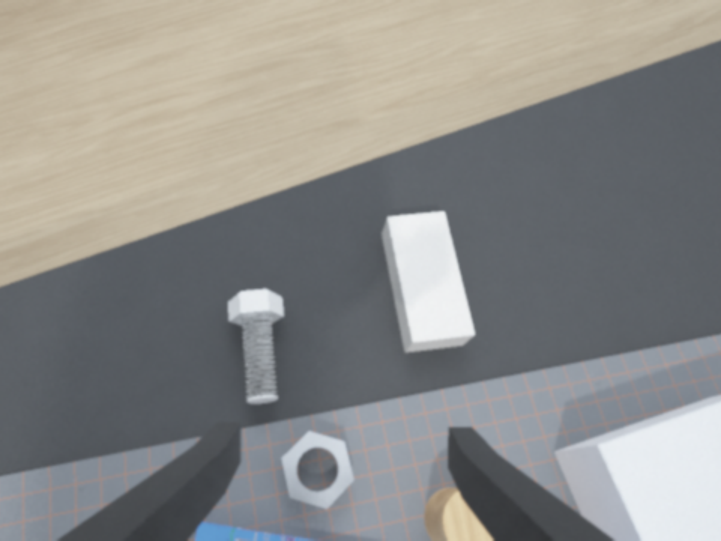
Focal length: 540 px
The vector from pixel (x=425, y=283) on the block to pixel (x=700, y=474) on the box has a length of 18.6 cm.
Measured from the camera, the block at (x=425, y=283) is 36.7 cm away.
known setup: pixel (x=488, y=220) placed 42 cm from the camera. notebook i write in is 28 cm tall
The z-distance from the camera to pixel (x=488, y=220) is 42 cm.
